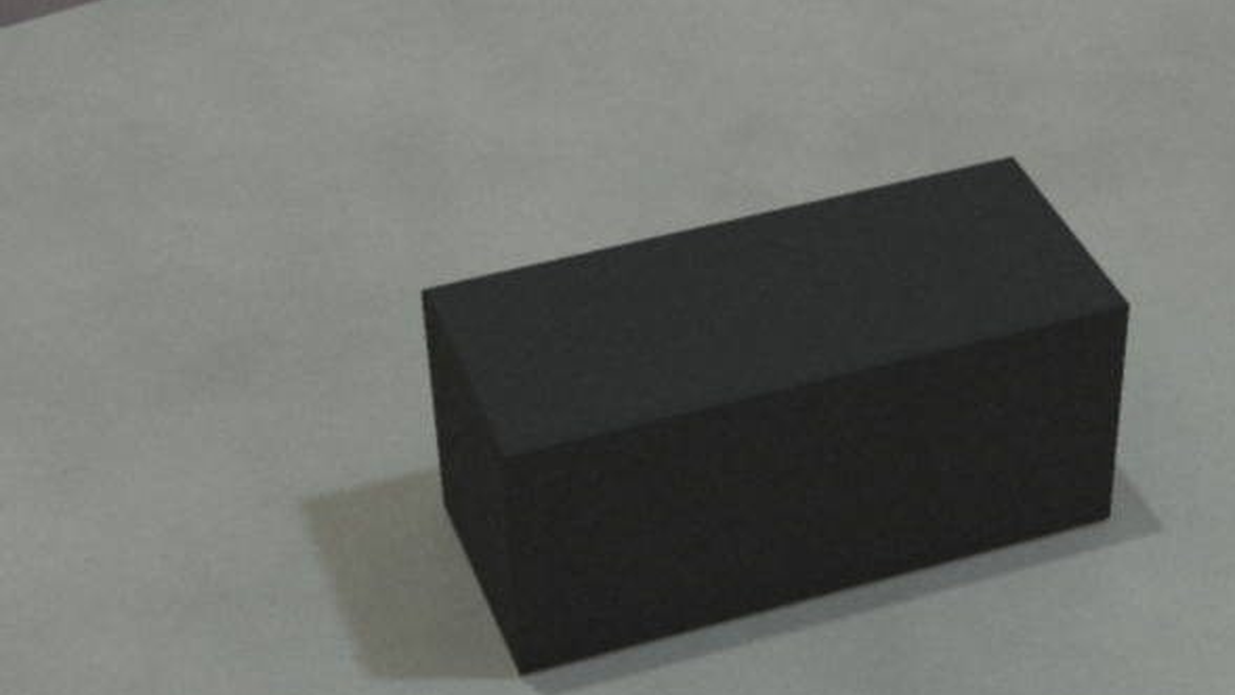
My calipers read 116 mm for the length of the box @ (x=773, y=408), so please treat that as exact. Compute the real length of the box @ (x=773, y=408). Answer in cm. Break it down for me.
Actual size ≈ 11.6 cm (given)
So the length is 11.6 cm.
